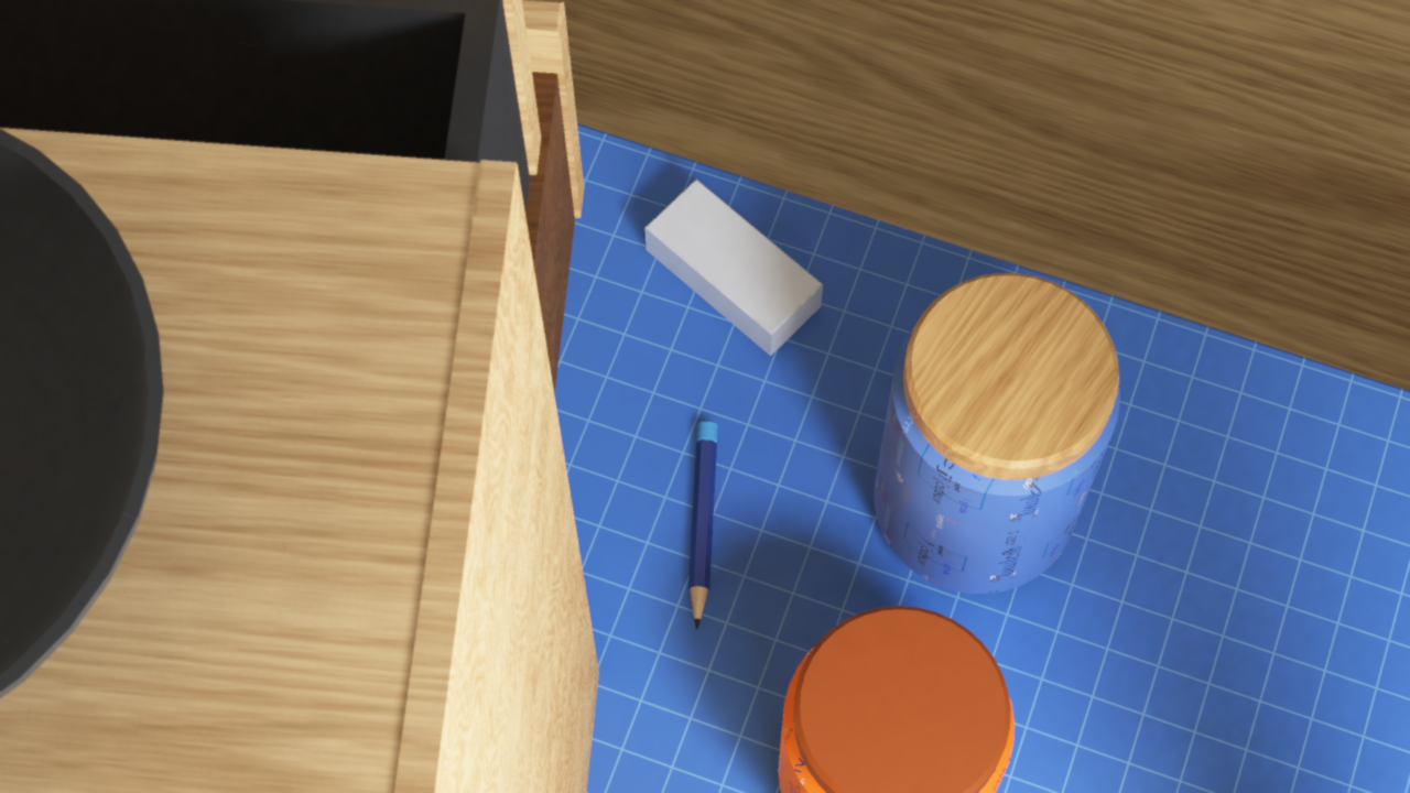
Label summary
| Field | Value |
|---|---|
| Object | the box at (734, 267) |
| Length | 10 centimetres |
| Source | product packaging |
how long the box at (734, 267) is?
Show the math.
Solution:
Physical size ≈ 10.0 cm (as stated)
No estimate is needed, so the answer is 10.0 cm.
